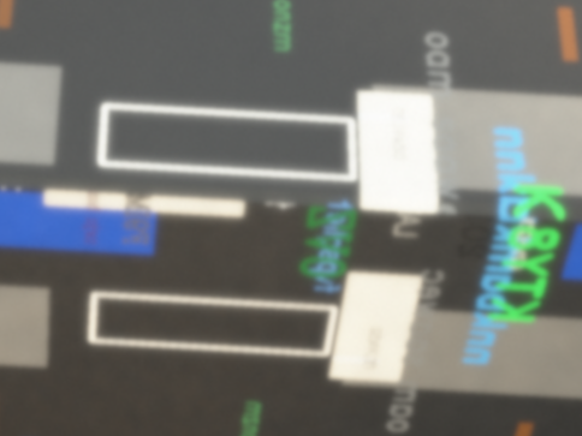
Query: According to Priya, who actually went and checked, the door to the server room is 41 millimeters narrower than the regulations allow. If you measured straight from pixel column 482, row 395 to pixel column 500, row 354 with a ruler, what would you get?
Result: roughly 6 millimeters
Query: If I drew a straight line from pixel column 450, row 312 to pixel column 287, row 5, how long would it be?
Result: roughly 32 millimeters
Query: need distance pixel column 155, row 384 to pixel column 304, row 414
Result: roughly 15 millimeters
